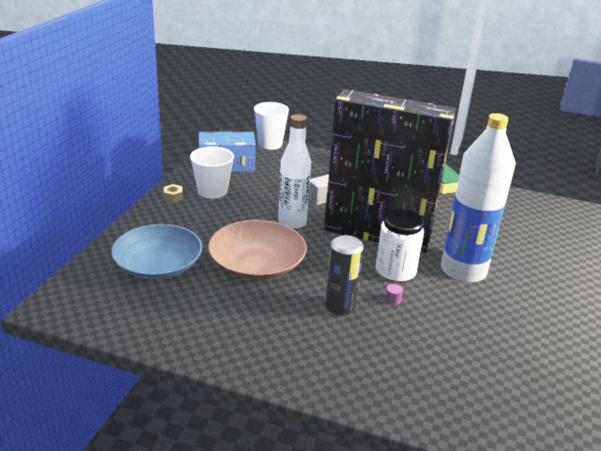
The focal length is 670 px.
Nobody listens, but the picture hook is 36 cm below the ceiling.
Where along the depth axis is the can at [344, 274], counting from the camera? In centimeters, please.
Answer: ~109 cm
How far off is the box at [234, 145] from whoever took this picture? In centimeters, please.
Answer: ~152.4 cm
